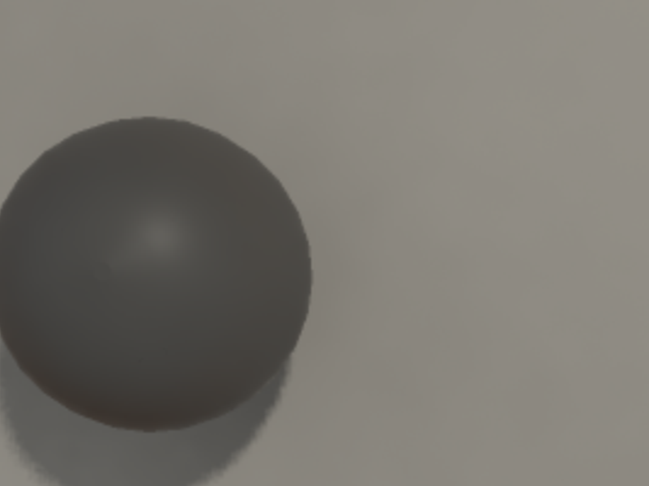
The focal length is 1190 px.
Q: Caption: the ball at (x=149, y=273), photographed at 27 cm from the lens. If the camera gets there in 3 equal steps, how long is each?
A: That would be 9 cm.
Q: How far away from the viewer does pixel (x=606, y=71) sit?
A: Depth: 33.4 cm.
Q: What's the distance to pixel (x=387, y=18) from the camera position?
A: That's 34.4 cm.
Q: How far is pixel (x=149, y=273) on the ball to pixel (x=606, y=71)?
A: I get 14.6 cm.
